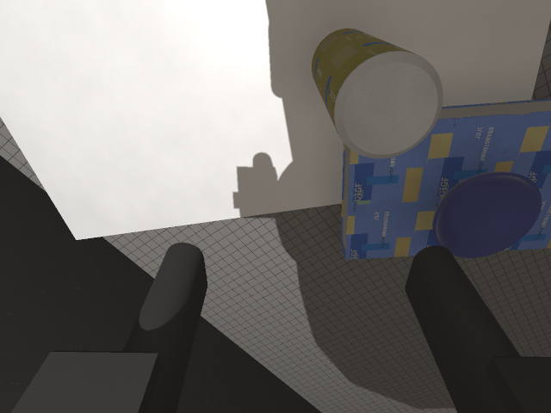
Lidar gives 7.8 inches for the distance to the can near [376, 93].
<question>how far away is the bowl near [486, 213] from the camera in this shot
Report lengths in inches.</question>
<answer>15.4 inches</answer>
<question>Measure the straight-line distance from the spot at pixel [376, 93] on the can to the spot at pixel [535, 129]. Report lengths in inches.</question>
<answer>9.9 inches</answer>
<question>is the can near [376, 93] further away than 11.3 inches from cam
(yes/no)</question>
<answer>No</answer>
